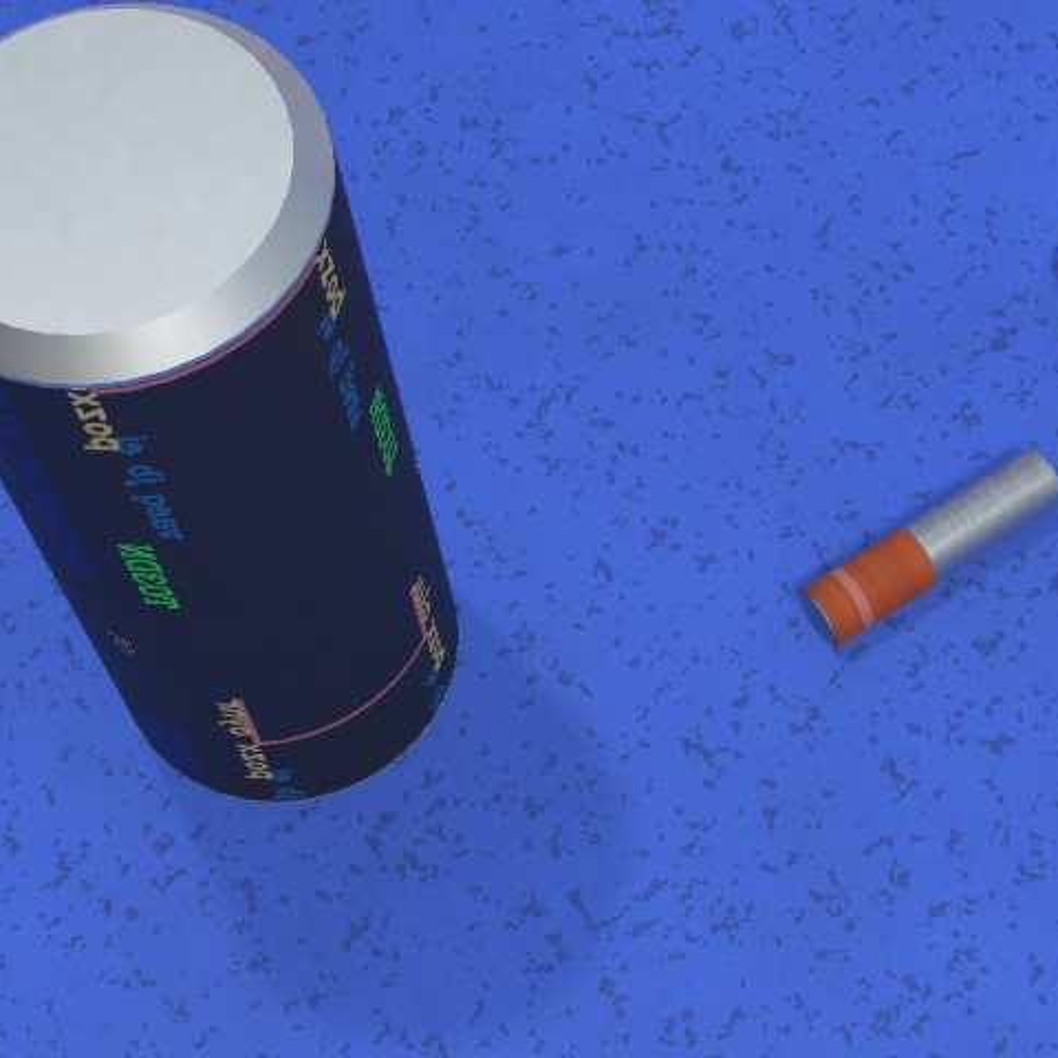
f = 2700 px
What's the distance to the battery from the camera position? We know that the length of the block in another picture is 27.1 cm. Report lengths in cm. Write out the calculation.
True size ~ 4.5 cm
Opposite edges: (811, 622), (1054, 470)
Size in pixels = sqrt((1054 - 811)**2 + (622 - 470)**2) = 287 px
Distance from the camera = focal length * true size / size in pixels = 2700 * 4.5 / 287 = 42.3 cm
